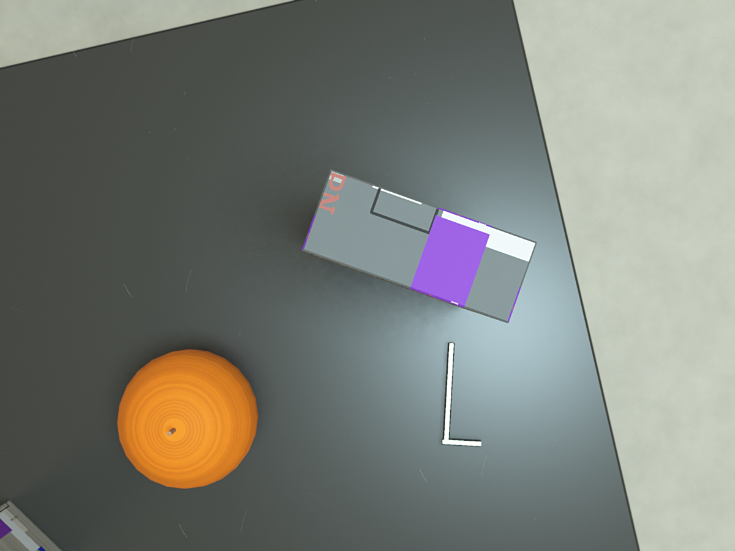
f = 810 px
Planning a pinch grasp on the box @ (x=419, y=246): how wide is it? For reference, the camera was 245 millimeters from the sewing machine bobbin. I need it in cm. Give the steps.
Depth ≈ 33.7 cm
Opposite edges: (404, 287), (433, 205)
Size in pixels = √((433 - 404)² + (287 - 205)²) = 87 px
Actual size = depth × size in pixels / focal length = 33.7 × 87 / 810 = 3.6 cm
